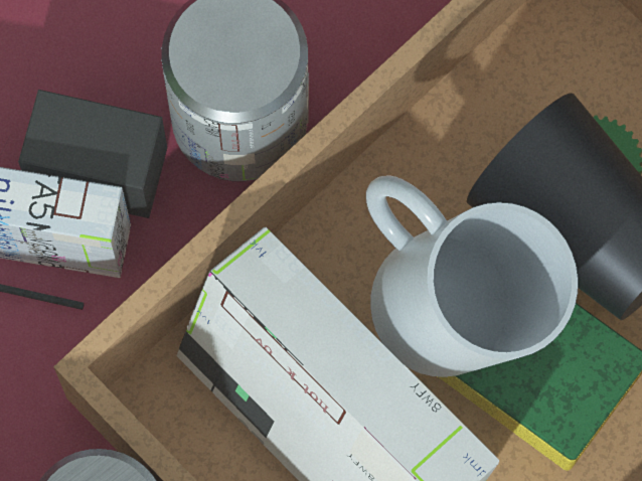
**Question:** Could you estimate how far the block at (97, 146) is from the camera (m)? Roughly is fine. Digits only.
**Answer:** 1.4

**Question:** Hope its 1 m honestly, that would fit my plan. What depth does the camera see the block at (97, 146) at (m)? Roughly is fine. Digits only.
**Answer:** 1.4

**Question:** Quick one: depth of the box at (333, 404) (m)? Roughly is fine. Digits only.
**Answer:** 1.3

